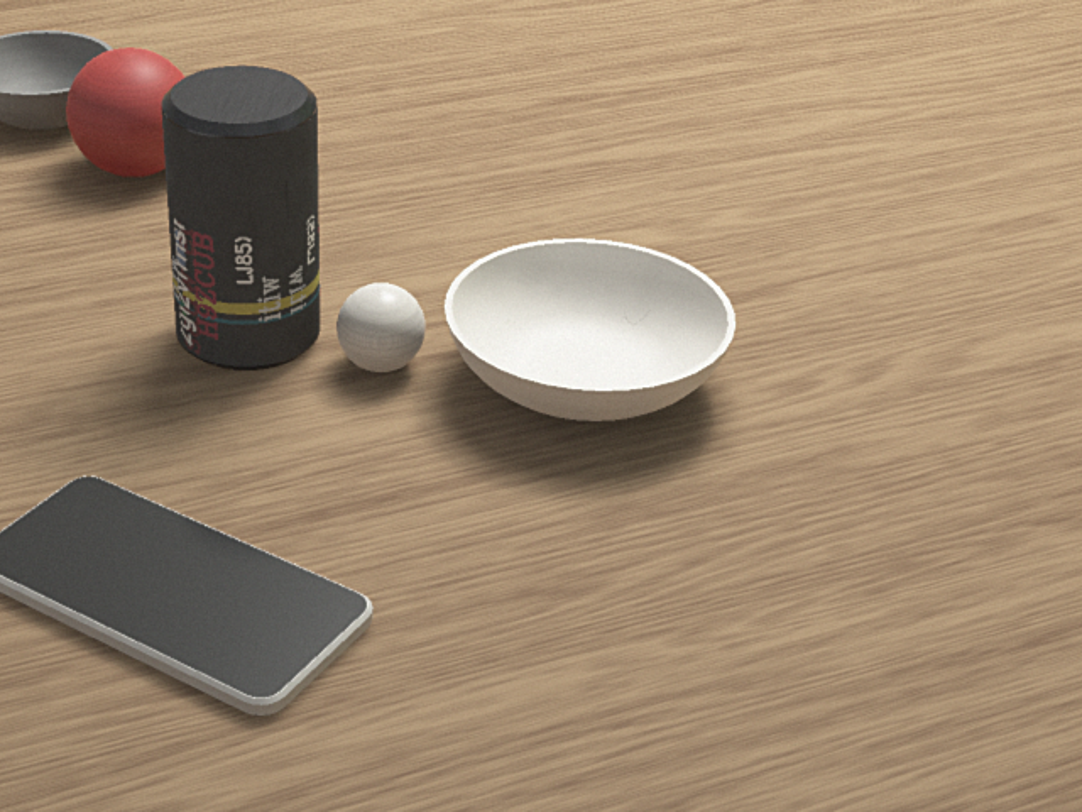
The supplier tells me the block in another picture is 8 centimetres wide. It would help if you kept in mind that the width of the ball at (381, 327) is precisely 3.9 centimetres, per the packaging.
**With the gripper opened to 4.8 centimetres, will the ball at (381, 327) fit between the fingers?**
Yep.

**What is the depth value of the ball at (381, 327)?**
That's 83.2 centimetres.

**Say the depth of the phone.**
71.3 centimetres from the camera.

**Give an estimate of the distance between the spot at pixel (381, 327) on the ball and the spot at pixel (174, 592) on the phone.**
It comes to 17.4 centimetres.

